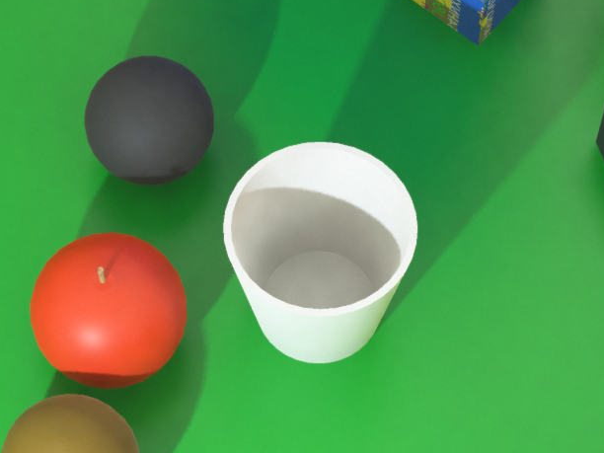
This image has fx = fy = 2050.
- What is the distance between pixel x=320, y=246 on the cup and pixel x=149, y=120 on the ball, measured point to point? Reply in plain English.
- Just about 9 centimeters.
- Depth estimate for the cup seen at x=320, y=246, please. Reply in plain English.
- Around 89 centimeters.
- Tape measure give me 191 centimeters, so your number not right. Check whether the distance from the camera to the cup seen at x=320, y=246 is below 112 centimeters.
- nope
